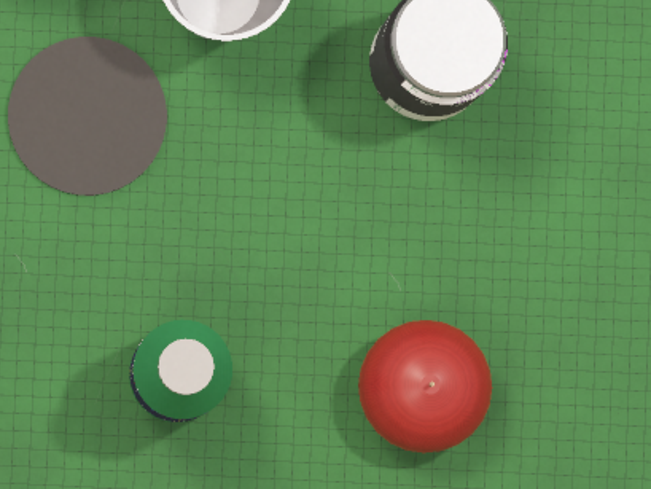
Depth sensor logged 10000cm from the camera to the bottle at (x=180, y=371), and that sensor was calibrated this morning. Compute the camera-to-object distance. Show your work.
10000cm can't be right, so I'll go by the picture.
Physical span ≈ 5.6 cm
Edge pixels: (129, 371), (231, 371)
Apparent span = 231 - 129 = 102 px
Focal length ≈ 4590 px
Depth = focal length × physical span / apparent span = 4590 × 5.6 / 102 = 252.0 cm
